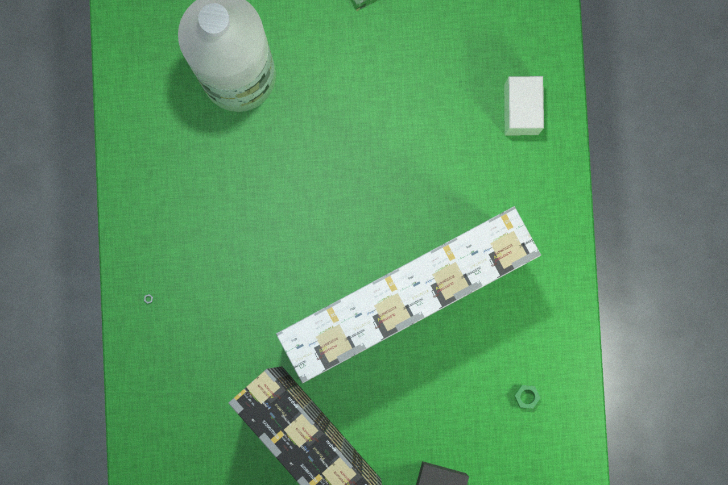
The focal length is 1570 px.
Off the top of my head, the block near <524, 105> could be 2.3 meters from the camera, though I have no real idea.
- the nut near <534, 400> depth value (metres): 1.8
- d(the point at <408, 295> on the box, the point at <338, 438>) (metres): 0.2
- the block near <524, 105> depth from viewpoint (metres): 1.8
